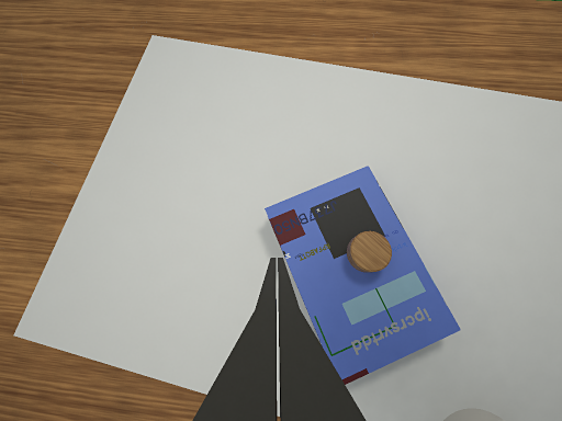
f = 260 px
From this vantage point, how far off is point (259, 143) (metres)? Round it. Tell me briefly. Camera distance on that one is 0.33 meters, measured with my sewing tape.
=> Using the given value, 0.33 meters.
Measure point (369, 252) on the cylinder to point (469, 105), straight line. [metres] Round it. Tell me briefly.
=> Straight line: 0.25 meters.
